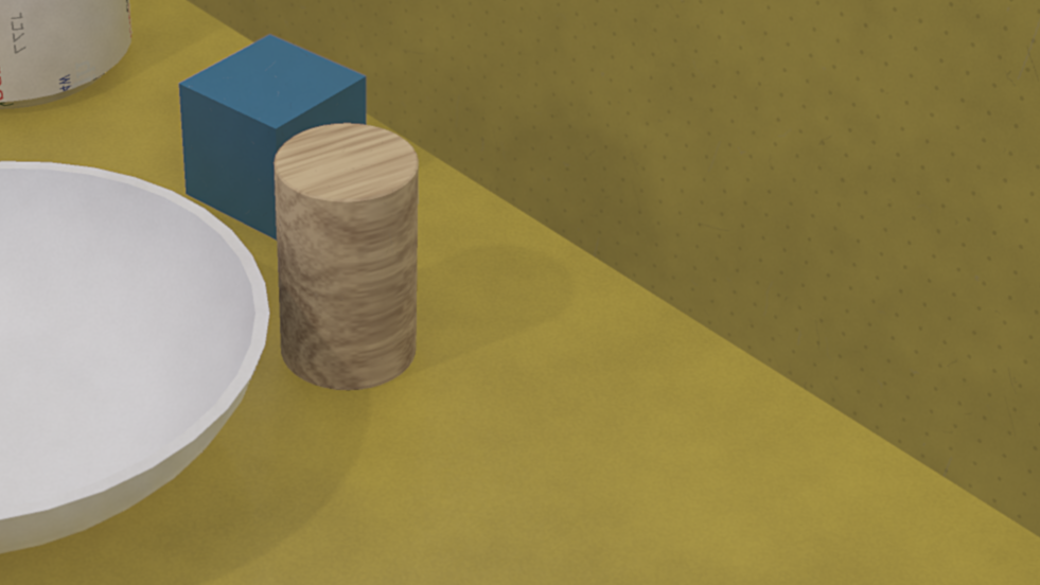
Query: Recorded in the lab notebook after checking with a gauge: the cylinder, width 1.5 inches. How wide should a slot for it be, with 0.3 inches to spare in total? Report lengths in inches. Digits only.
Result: 1.8
